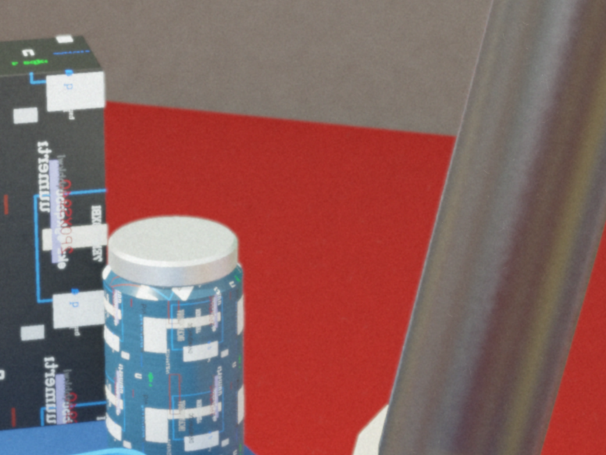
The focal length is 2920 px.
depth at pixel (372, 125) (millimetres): 3969
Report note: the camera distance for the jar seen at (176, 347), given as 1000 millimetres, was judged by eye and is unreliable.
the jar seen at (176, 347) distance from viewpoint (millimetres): 1559
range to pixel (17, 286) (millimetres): 1636
